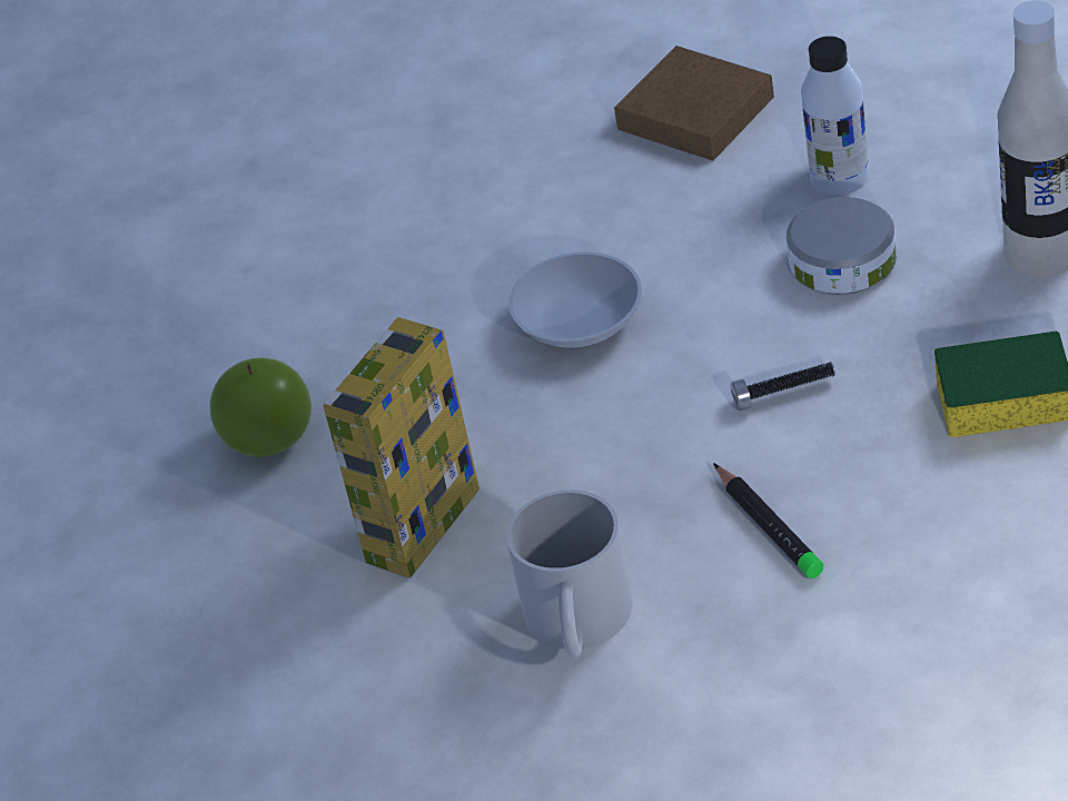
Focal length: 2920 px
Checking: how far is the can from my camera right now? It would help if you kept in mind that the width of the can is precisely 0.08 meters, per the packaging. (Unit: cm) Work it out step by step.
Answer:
Physical size = 8.0 cm (as stated)
Edge pixels: (787, 252), (895, 239)
Size in pixels = √((895 - 787)² + (252 - 239)²) = 109 px
Distance = focal length × physical size / size in pixels = 2920 × 8.0 / 109 = 214.3 cm
